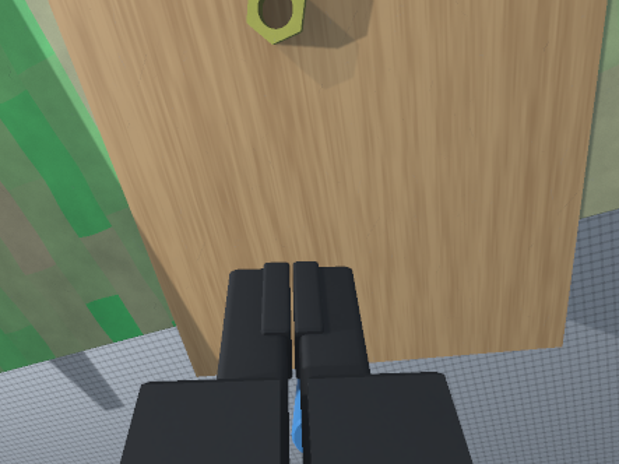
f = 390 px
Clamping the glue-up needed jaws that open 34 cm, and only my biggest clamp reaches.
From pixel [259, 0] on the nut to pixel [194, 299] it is 28 cm.
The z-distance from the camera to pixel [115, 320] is 42 cm.
